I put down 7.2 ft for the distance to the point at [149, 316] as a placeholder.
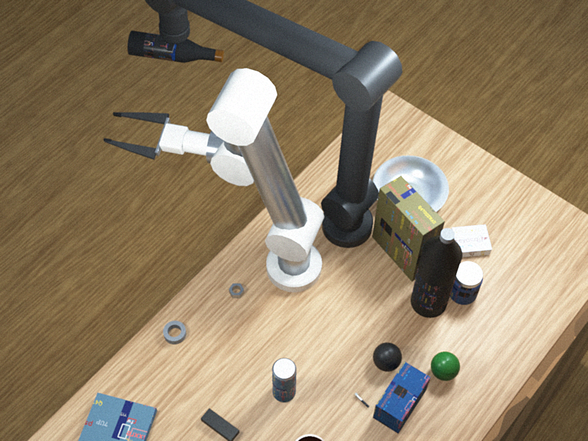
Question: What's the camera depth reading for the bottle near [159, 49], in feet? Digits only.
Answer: 7.6

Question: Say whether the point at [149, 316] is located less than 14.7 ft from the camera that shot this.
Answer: Yes

